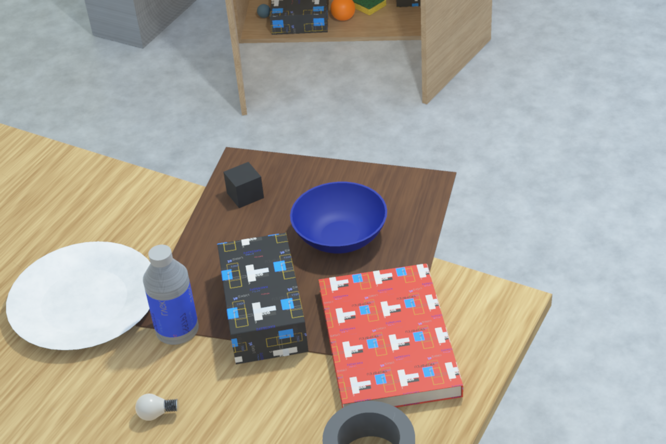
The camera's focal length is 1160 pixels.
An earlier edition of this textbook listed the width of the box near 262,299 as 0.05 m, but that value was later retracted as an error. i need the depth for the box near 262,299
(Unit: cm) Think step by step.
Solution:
True size: about 9.9 cm
Edge pixels: (225, 304), (298, 292)
Size in the image = sqrt((298 - 225)^2 + (304 - 292)^2) = 74 px
Distance = focal length * true size / size in the image = 1160 * 9.9 / 74 = 155.2 cm
